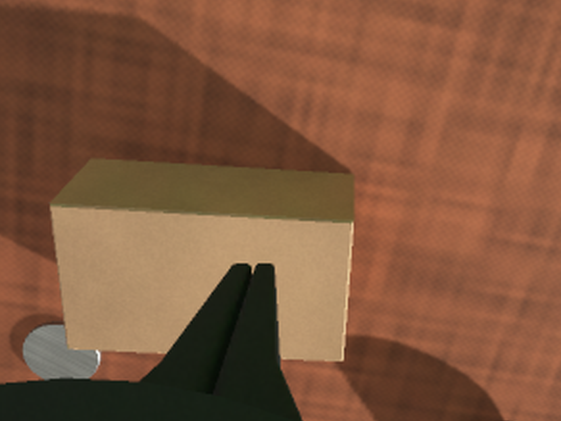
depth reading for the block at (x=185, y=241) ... 6.4in.
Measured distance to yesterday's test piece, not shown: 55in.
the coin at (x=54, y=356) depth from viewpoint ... 8.6in.
